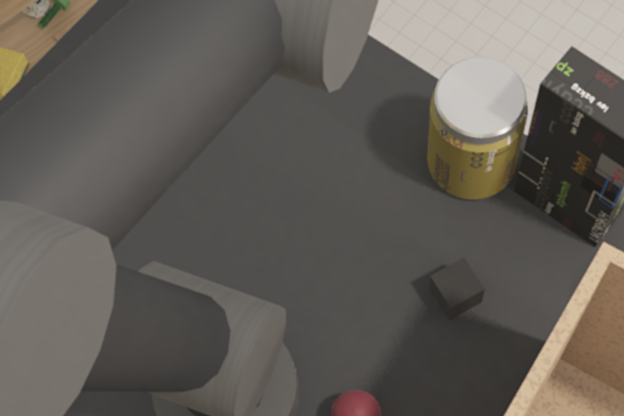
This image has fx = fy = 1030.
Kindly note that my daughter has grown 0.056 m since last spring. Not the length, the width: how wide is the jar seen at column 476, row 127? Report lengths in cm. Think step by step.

Depth ≈ 82.0 cm
Edges: (429, 125), (522, 131)
Span in the image = √((522 − 429)² + (131 − 125)²) = 93 px
Physical span = depth × span in the image / focal length = 82.0 × 93 / 1030 = 7.4 cm
